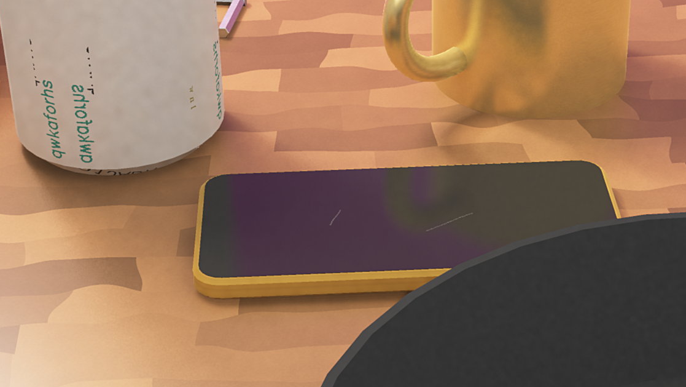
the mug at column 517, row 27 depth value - 61.5 centimetres
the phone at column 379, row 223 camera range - 55.6 centimetres
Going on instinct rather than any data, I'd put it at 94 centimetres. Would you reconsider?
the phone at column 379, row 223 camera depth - 55.6 centimetres
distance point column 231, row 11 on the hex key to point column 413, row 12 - 8 centimetres
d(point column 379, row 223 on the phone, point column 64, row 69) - 12.5 centimetres
